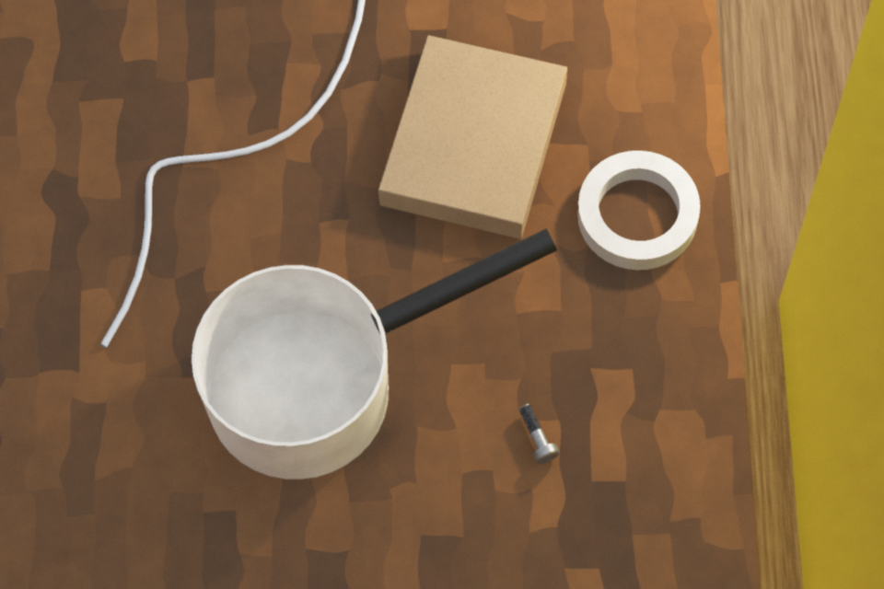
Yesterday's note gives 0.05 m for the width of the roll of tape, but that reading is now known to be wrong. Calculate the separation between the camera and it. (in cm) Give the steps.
Actual size ≈ 11.0 cm
Endpoints: (579, 202), (697, 218)
Size in pixels = √((697 − 579)² + (218 − 202)²) = 119 px
Focal length ≈ 2170 px
Depth = focal length × actual size ÷ size in pixels = 2170 × 11.0 ÷ 119 = 200.6 cm
